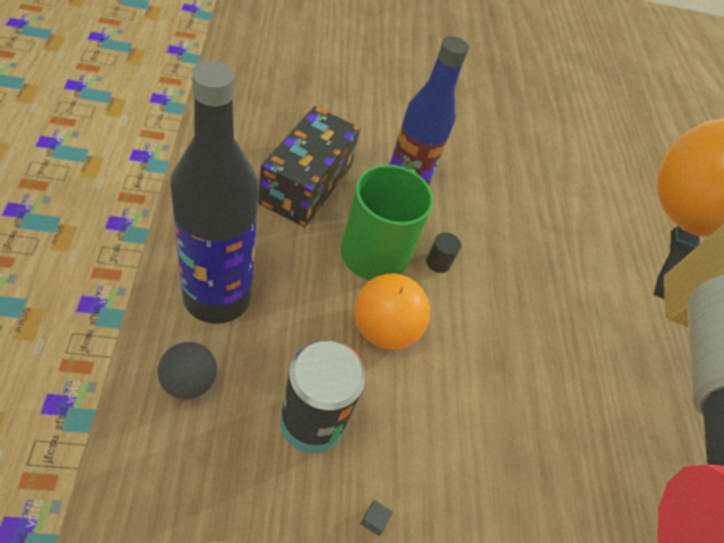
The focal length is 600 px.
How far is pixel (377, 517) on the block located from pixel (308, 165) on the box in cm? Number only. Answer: 39.9
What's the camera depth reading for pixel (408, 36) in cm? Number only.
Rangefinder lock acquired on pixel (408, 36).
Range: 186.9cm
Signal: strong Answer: 186.9
